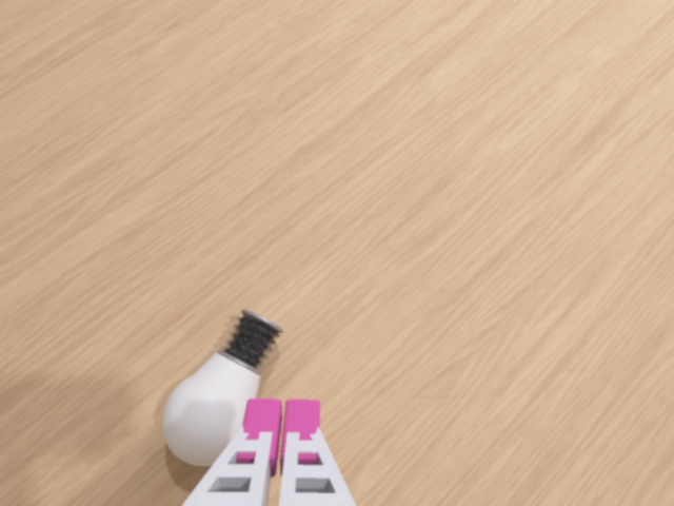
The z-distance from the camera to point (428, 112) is 305 mm.
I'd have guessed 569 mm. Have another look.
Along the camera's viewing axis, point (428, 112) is 305 mm out.
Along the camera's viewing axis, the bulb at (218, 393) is 206 mm out.
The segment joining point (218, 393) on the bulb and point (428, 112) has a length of 224 mm.
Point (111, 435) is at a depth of 237 mm.
